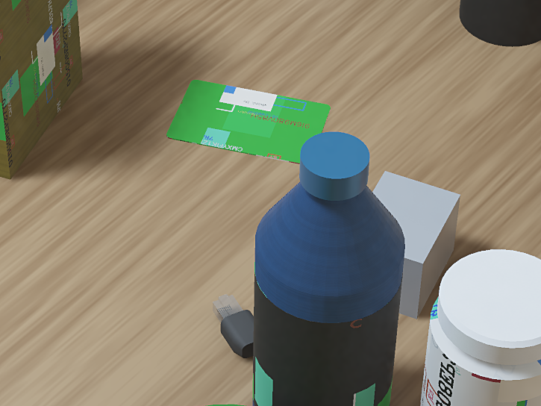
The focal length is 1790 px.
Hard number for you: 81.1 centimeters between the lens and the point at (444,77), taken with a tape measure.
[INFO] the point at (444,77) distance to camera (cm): 81.1
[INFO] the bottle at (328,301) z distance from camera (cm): 59
